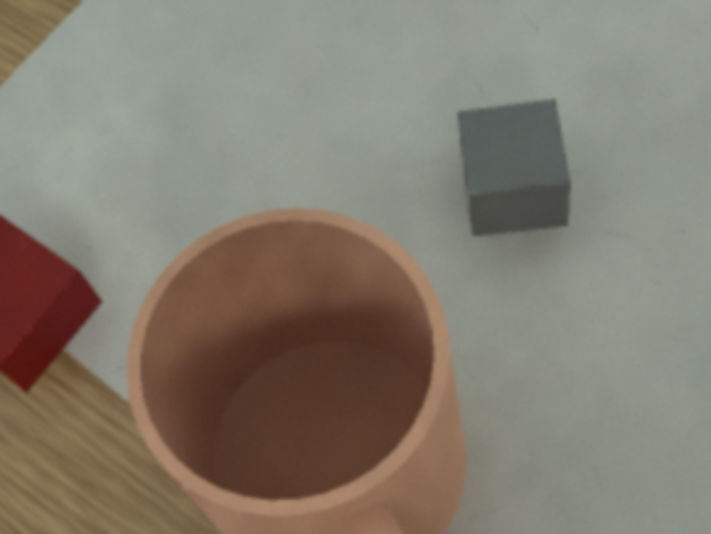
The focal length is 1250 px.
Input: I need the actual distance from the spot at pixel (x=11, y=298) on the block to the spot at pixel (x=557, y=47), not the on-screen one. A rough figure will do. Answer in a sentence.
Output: That's roughly 17cm.
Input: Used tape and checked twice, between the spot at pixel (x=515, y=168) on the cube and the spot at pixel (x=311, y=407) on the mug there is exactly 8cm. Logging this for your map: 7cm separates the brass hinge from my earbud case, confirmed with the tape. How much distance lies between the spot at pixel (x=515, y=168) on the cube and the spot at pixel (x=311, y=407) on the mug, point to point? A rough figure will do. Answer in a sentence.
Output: I get 8cm.
